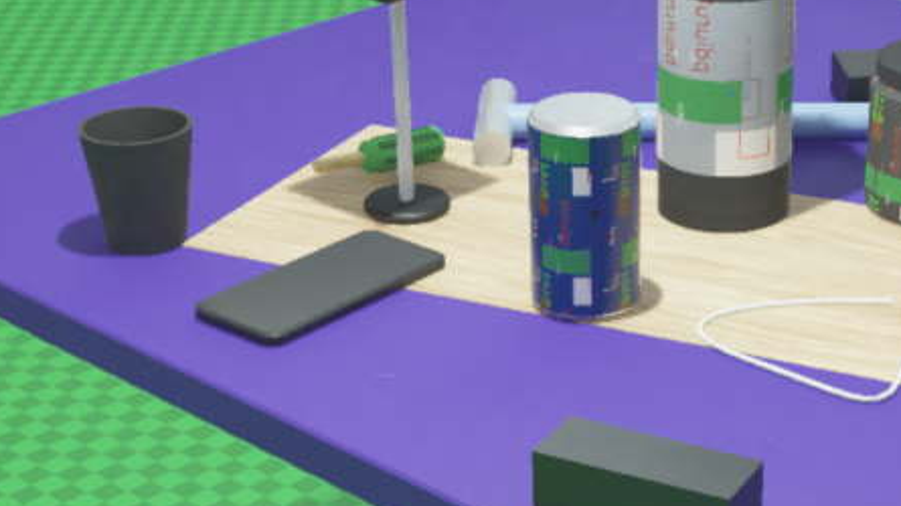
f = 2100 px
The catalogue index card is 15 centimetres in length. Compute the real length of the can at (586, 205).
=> approximately 13.2 centimetres
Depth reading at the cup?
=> approximately 128.7 centimetres
